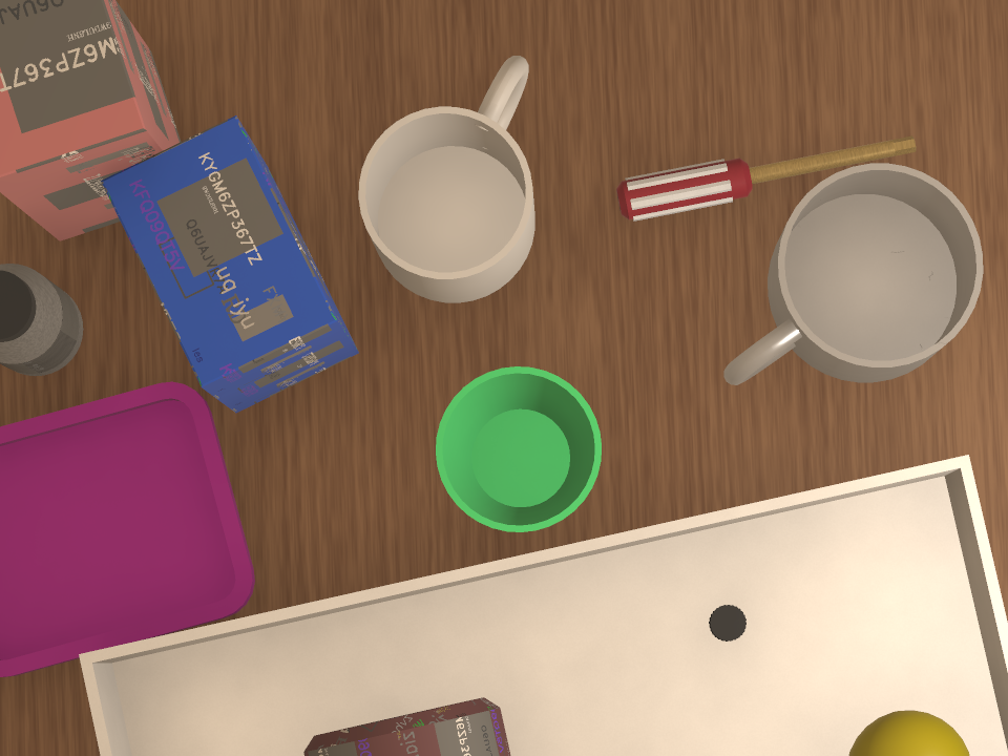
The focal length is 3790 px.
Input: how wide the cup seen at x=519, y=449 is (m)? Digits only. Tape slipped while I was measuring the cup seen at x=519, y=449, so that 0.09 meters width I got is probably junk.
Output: 0.07
